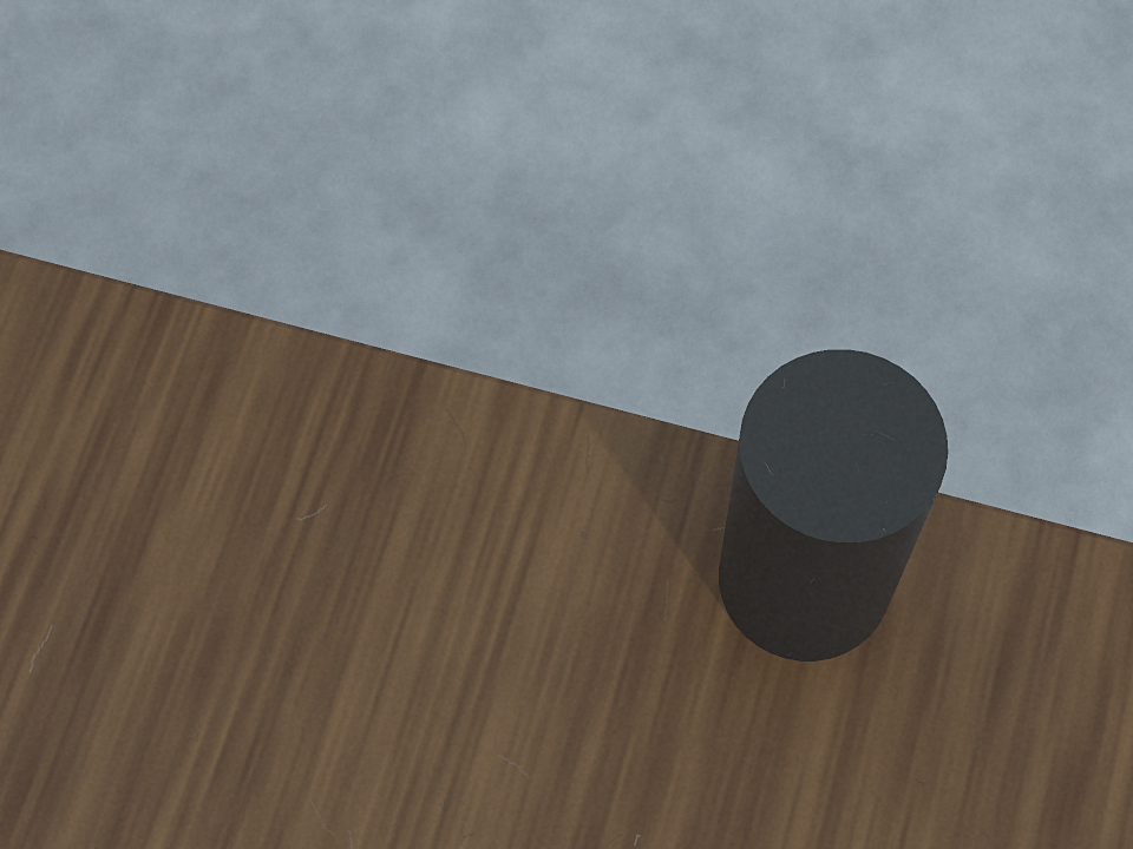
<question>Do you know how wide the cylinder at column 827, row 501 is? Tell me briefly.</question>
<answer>41 mm, roughly.</answer>
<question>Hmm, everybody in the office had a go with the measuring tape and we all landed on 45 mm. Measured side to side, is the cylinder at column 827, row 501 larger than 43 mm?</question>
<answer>Yes.</answer>
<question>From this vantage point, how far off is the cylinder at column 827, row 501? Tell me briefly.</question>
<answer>436 mm.</answer>
